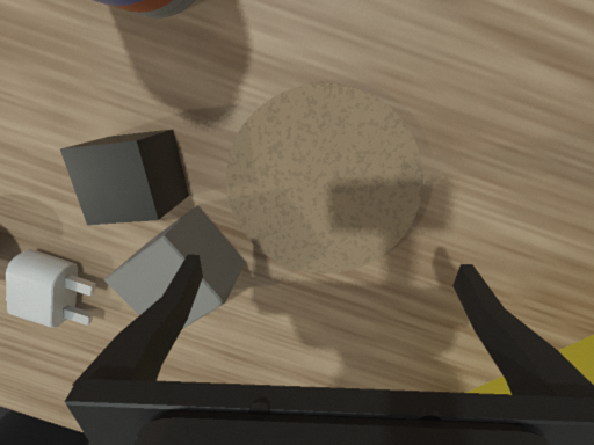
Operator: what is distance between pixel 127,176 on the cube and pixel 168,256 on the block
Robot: 0.037 meters
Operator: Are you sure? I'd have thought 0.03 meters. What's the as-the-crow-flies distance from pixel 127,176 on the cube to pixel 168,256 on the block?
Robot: 0.037 meters
